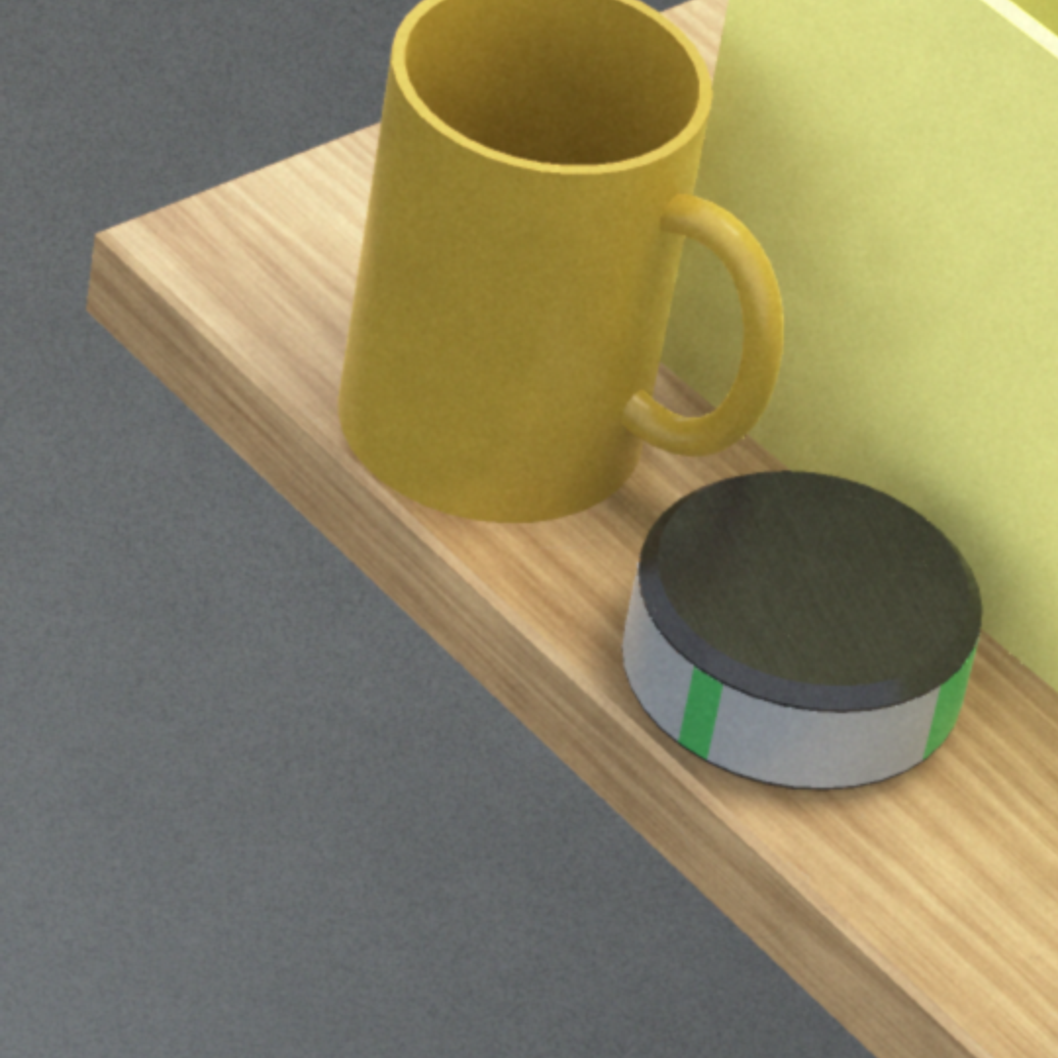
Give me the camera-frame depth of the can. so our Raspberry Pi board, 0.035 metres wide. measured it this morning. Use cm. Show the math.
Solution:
Physical size ~ 8.4 cm
Edge pixels: (631, 596), (971, 664)
Apparent size = sqrt((971 - 631)**2 + (664 - 596)**2) = 347 px
Focal length ~ 6110 px
Depth = focal length * physical size / apparent size = 6110 * 8.4 / 347 = 147.9 cm
